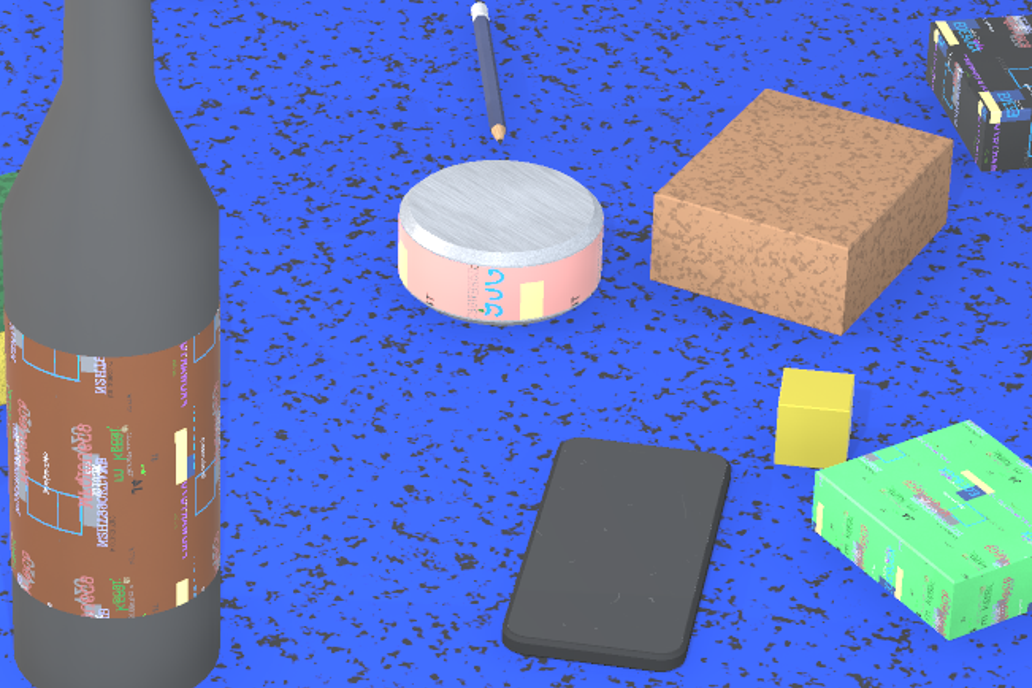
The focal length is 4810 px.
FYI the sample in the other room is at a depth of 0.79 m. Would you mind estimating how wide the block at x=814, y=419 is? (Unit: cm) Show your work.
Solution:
Depth ≈ 188.7 cm
Edge pixels: (777, 415), (850, 422)
Size in pixels = √((850 − 777)² + (422 − 415)²) = 73 px
Actual size = depth × size in pixels / focal length = 188.7 × 73 / 4810 = 2.9 cm
